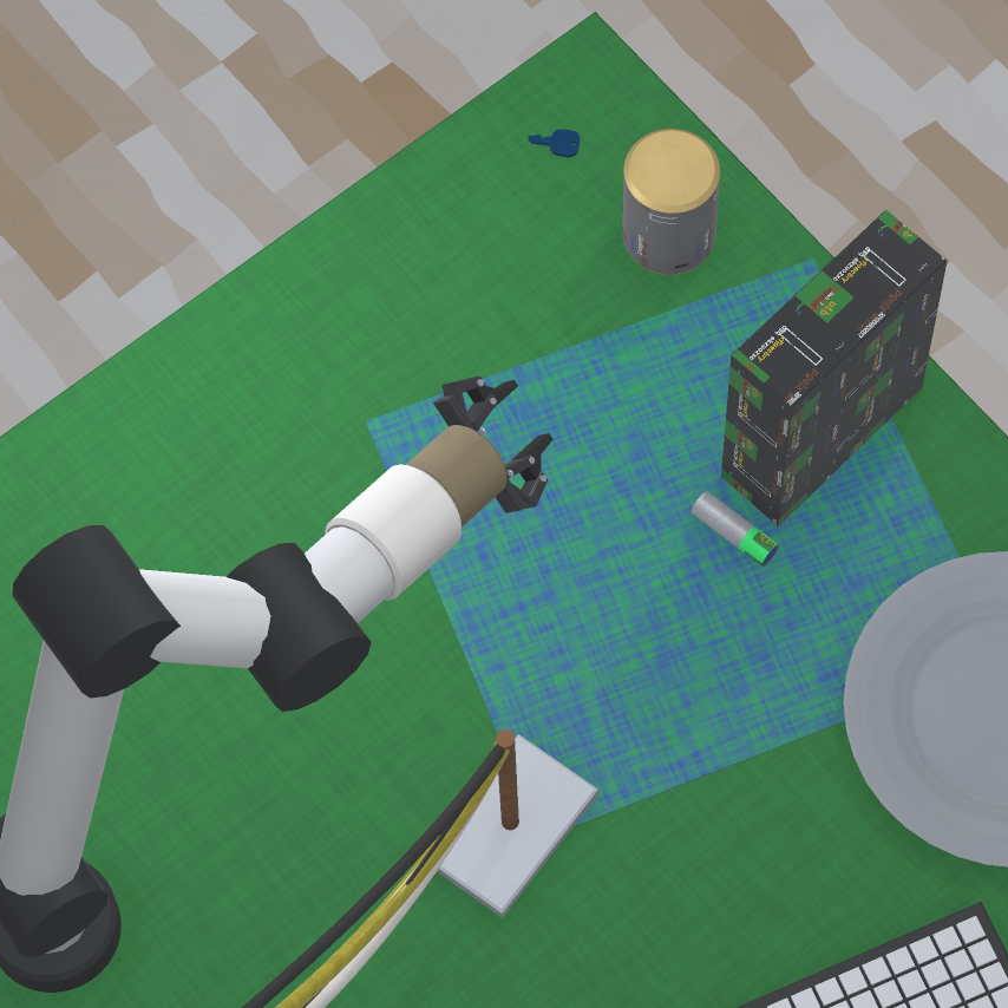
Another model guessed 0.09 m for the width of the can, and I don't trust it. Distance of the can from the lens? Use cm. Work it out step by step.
Actual size ≈ 7.2 cm
Opposite edges: (624, 200), (717, 202)
Size in pixels = √((717 - 624)² + (202 - 200)²) = 93 px
Focal length ≈ 3590 px
Distance from the camera = focal length · actual size / size in pixels = 3590 · 7.2 / 93 = 277.9 cm
